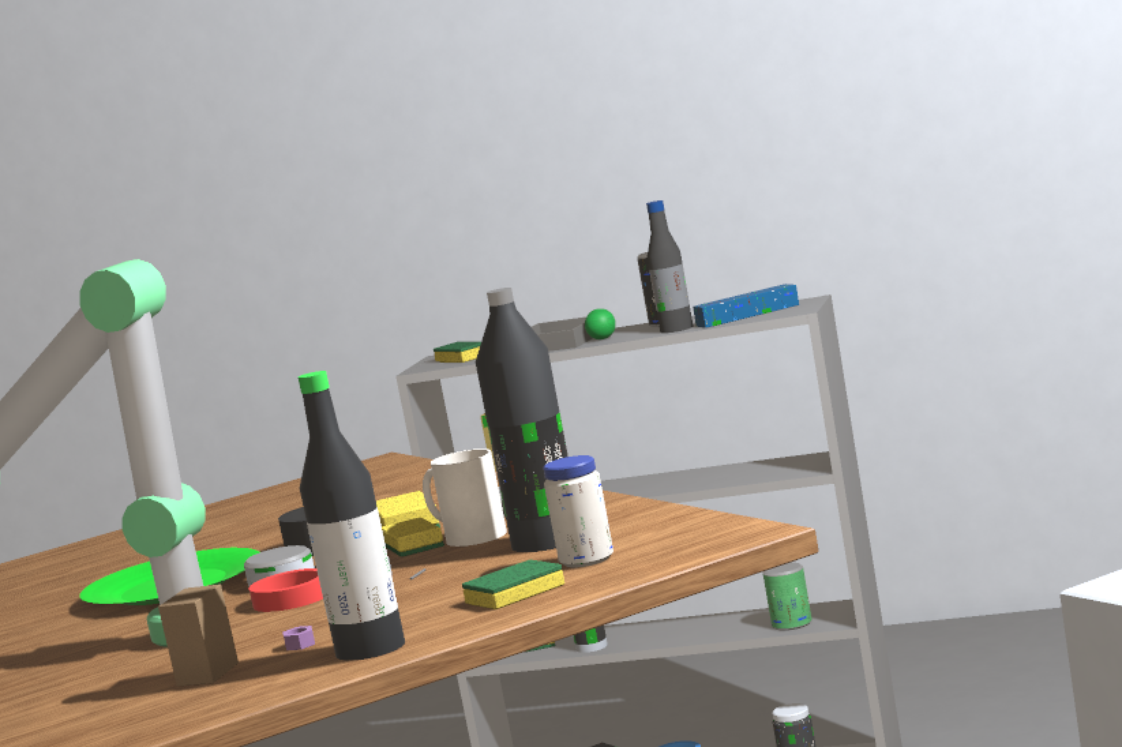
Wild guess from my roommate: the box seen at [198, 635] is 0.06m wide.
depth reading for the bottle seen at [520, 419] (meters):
2.56
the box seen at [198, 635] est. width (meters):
0.07
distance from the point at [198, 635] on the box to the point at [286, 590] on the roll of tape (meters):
0.27
